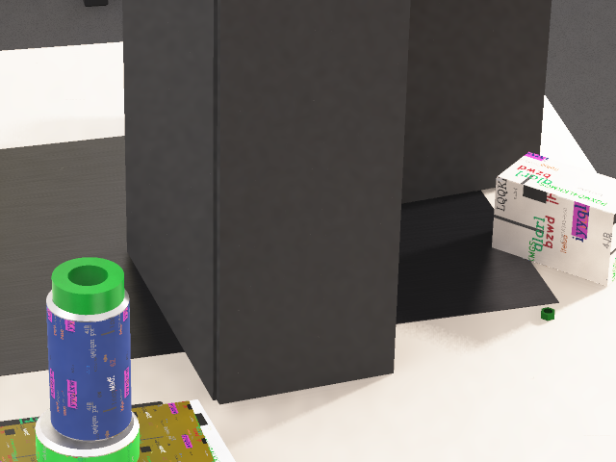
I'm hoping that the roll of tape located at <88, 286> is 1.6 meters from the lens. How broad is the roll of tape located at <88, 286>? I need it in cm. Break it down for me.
Distance ≈ 191.9 cm
Opposite edges: (52, 285), (123, 285)
Apparent span = 123 - 52 = 71 px
Focal length ≈ 2440 px
Physical span = distance × apparent span / focal length = 191.9 × 71 / 2440 = 5.6 cm
